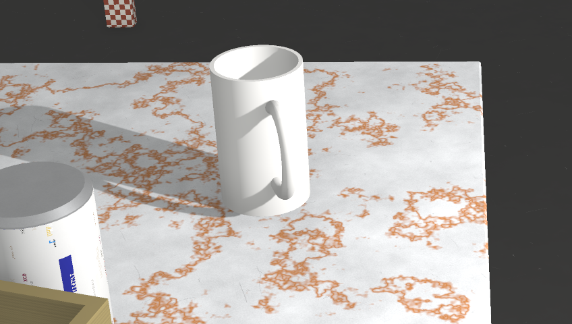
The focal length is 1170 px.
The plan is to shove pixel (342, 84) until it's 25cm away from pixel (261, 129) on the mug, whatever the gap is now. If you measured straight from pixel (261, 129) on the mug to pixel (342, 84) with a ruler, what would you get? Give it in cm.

24.4cm

